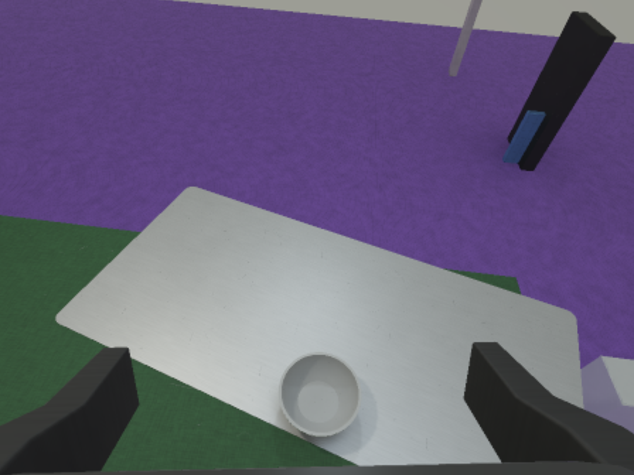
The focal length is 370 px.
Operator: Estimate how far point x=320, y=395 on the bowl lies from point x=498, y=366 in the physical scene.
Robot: 347 millimetres
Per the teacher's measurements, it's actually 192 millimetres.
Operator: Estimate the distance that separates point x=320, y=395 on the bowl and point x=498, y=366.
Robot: 192 millimetres
